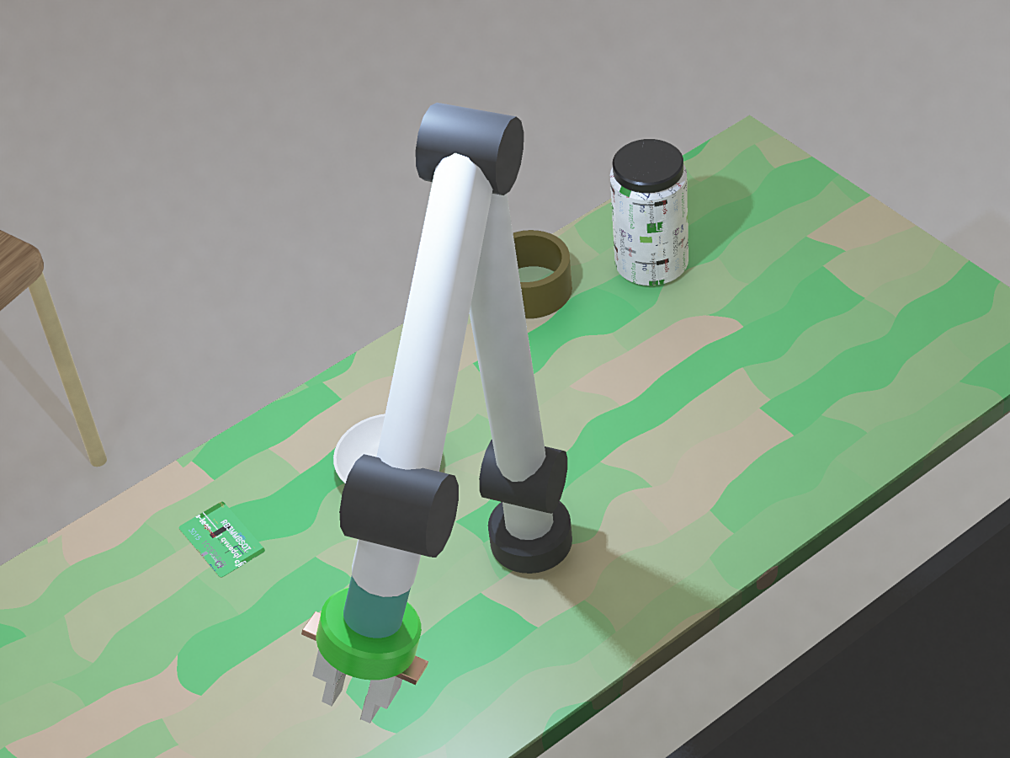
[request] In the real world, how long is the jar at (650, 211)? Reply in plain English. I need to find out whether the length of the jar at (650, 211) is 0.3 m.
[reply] Somewhere around 0.16 m.
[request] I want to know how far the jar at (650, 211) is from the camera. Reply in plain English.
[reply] Roughly 2.12 m.
